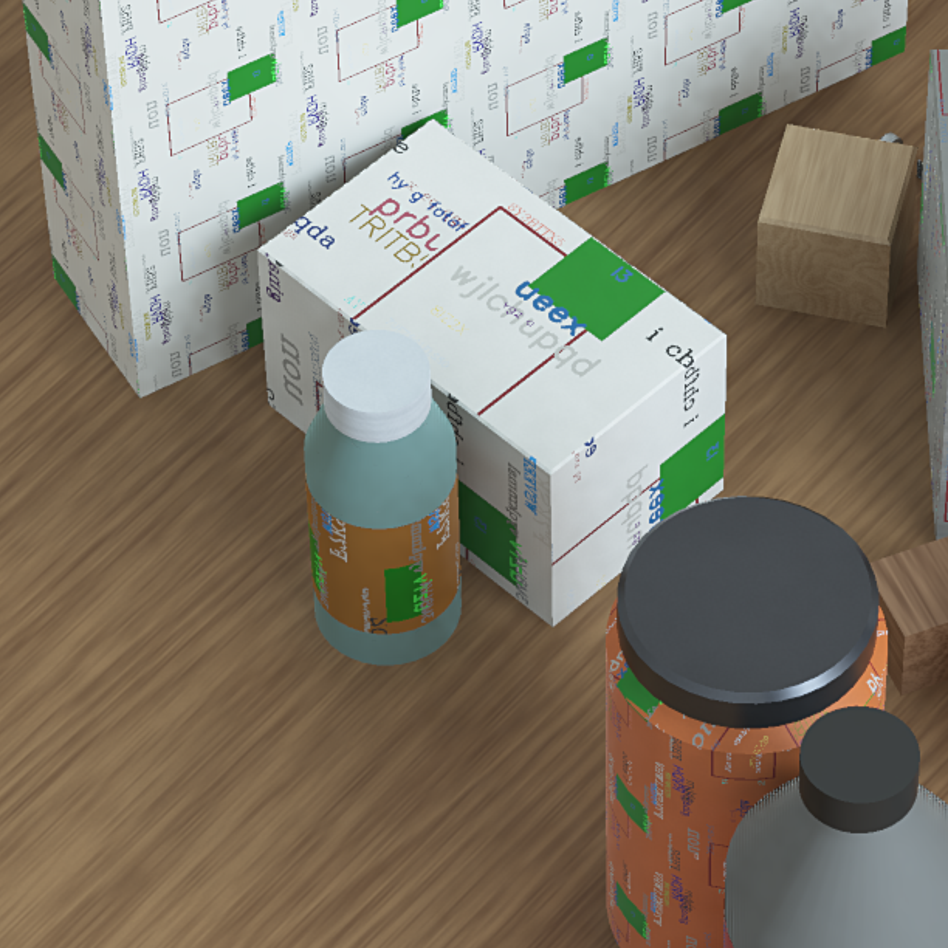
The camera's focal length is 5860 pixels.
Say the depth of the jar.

About 1.5m.

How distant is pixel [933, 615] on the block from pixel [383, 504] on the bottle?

About 0.16m.

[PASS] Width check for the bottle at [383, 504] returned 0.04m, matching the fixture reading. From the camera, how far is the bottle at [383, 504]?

About 1.55m.

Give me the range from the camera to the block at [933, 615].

About 1.57m.

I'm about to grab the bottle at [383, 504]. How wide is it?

0.04m.

